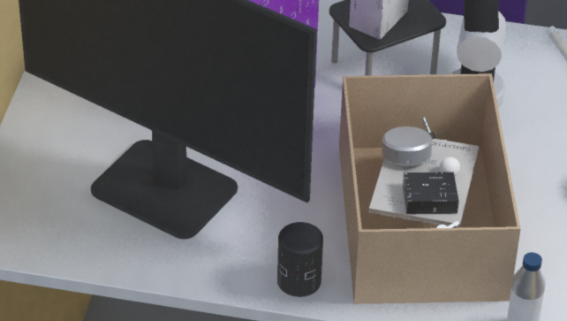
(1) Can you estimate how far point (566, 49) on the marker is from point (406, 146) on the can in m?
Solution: 0.55 m.
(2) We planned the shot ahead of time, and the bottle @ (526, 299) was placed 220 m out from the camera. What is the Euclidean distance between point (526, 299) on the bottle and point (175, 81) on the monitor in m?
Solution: 0.67 m.
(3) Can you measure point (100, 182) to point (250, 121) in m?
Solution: 0.38 m.
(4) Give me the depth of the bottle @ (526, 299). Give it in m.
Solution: That 220 m doesn't fit this picture. I'd estimate 3.13 m.
